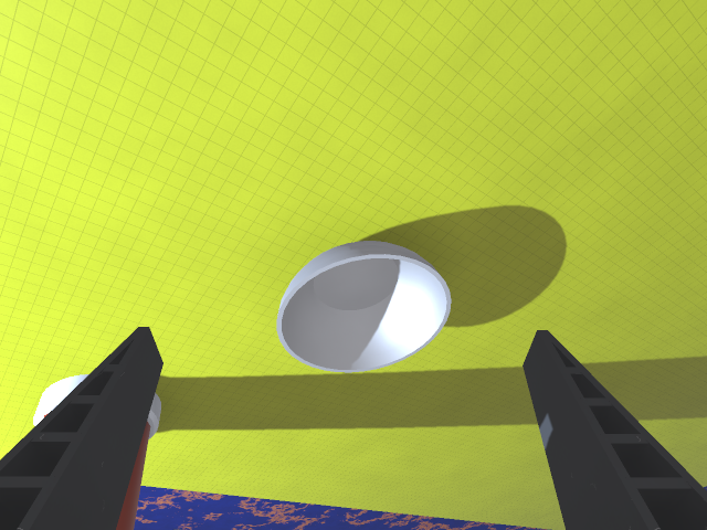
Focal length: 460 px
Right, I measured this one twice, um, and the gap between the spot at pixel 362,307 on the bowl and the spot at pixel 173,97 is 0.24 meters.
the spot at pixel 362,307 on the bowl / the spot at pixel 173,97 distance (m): 0.24
